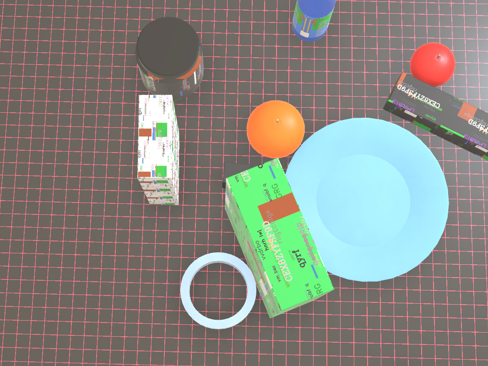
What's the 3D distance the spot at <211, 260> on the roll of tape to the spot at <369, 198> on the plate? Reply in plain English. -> The vector from the spot at <211, 260> on the roll of tape to the spot at <369, 198> on the plate has a length of 23 centimetres.
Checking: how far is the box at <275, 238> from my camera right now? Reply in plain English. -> The z-distance from the camera to the box at <275, 238> is 90.7 centimetres.
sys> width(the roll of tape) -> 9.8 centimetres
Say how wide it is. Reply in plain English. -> Measured across, the roll of tape comes to 9.8 centimetres.
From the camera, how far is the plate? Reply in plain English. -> In camera coordinates, the plate has a depth of 112.4 centimetres.
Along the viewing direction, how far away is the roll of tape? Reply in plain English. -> The camera depth at the roll of tape is 108.8 centimetres.
